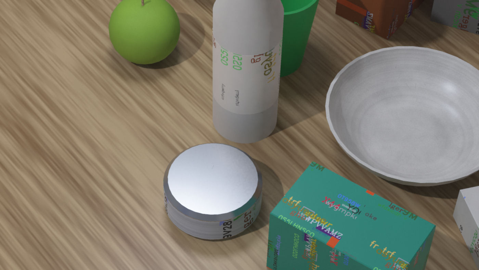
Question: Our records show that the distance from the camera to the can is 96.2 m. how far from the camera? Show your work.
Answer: 96.2 m can't be right, so I'll go by the picture.
Physical size ≈ 8.3 cm
Edges: (163, 191), (261, 191)
Size in the image = 261 - 163 = 98 px
Focal length ≈ 1130 px
Depth = focal length · physical size / size in the image = 1130 · 8.3 / 98 = 95.7 cm
